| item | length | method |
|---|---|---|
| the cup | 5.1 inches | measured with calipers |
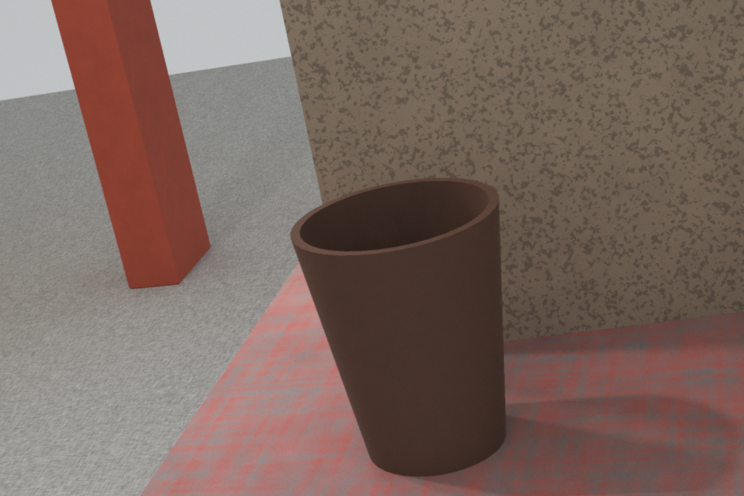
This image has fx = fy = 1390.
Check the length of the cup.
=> 5.1 inches
